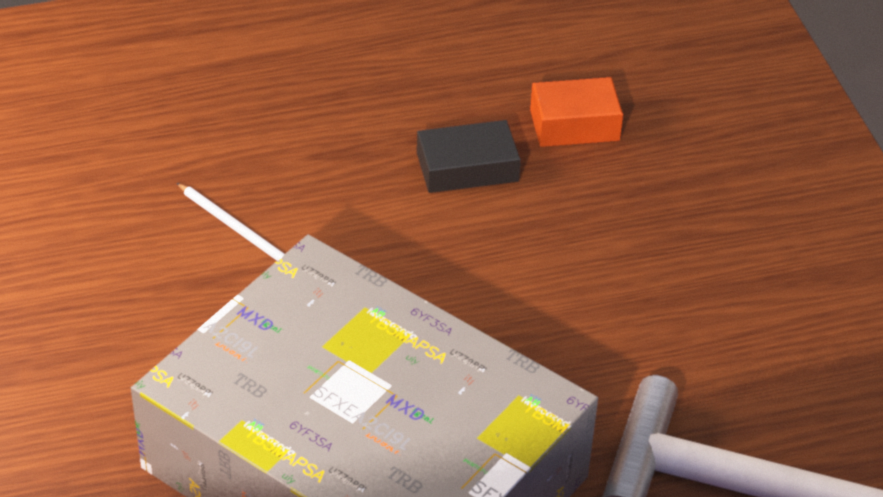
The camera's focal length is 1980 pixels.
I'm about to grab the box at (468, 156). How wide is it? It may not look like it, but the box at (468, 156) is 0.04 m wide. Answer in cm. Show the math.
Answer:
Real size ≈ 4.0 cm (from the question)
There's nothing to calculate: the width is 4.0 cm.
